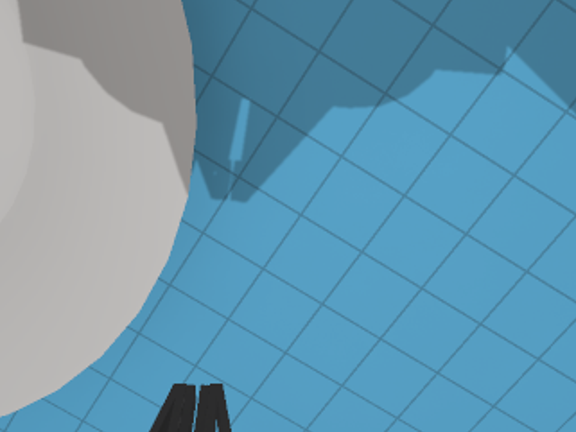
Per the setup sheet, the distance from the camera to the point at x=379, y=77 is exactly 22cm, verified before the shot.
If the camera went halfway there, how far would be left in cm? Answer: That would be 11 cm.
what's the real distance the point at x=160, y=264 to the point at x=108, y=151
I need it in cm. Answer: It comes to 4.9 cm.
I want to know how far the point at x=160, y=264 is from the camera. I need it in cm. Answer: 23.2 cm from the camera.
